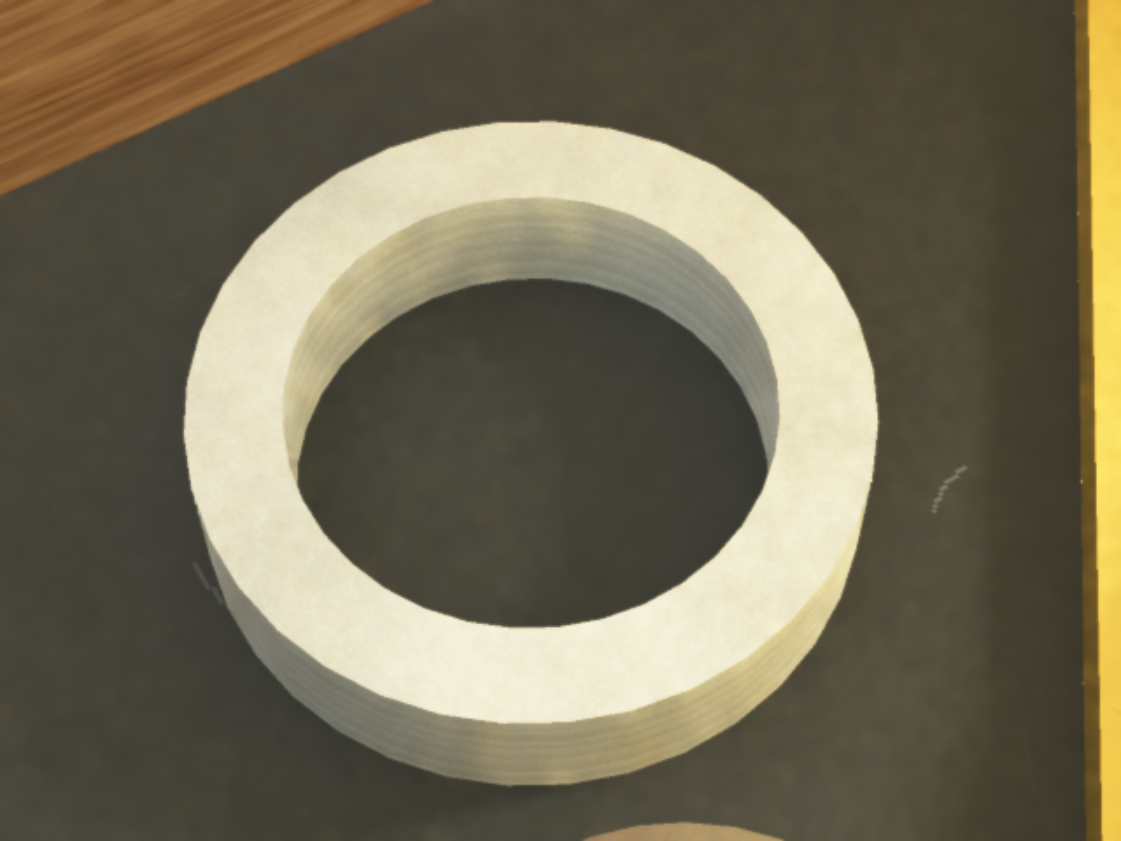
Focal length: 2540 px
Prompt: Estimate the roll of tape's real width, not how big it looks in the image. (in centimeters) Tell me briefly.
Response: Just about 10.3 centimeters.

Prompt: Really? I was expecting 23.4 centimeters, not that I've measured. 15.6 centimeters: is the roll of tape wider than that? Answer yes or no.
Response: no

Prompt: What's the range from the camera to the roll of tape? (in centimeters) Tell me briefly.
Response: Somewhere near 41.4 centimeters.

